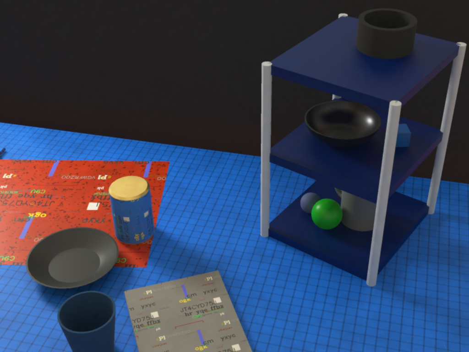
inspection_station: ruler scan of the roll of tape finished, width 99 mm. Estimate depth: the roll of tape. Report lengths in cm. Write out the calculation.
True span ≈ 9.9 cm (as stated)
Edges: (357, 30), (414, 36)
Span in the image = √((414 − 357)² + (36 − 30)²) = 57 px
Focal length ≈ 680 px
Distance = focal length × true span ÷ span in the image = 680 × 9.9 ÷ 57 = 118.1 cm
